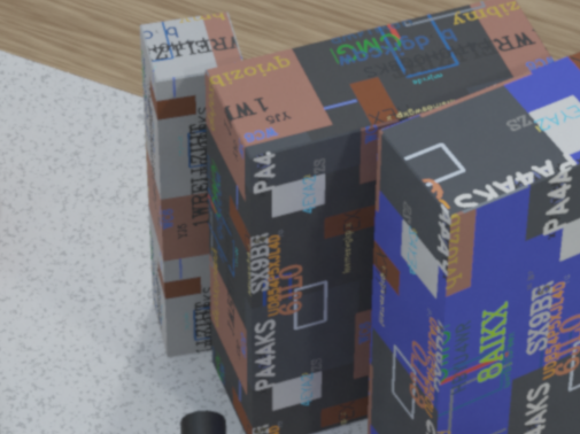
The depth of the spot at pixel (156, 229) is 4.6ft.
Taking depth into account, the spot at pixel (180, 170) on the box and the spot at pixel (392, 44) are 0.4ft apart.
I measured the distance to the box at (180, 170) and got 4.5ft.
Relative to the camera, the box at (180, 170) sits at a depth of 4.5ft.
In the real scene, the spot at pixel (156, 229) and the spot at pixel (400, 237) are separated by 0.6ft, point to point.
